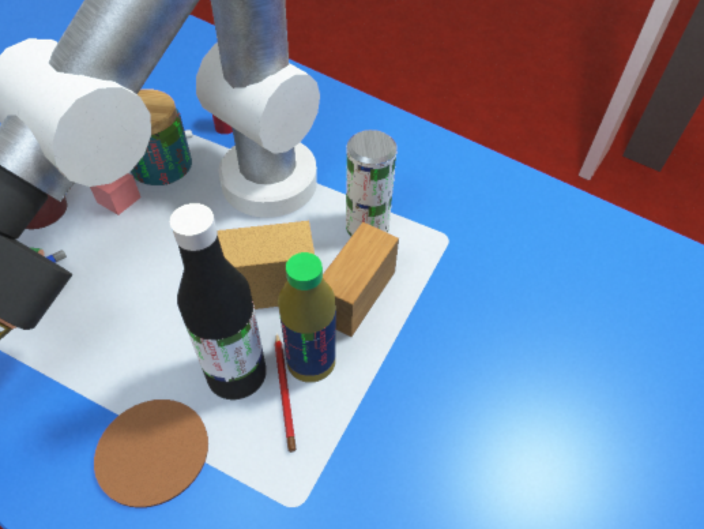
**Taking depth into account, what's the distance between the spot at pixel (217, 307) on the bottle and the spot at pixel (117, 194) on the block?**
12.7 inches

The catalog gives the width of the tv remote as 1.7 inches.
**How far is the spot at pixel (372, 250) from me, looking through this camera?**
24.8 inches

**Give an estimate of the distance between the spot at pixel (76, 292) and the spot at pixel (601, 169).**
67.4 inches

